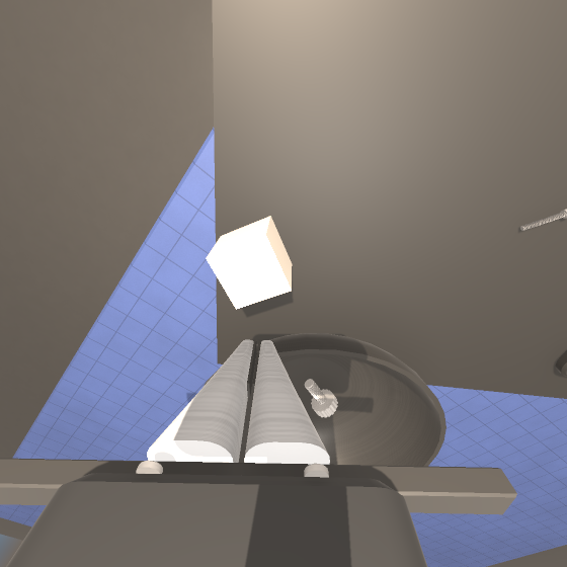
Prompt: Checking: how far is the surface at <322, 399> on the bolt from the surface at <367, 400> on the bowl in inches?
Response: 1.6 in.

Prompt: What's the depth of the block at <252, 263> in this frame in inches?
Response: 5.3 in.

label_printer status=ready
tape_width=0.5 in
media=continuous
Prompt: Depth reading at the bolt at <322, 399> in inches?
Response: 8.2 in.

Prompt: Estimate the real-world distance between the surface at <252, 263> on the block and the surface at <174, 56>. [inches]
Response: 40.6 in.

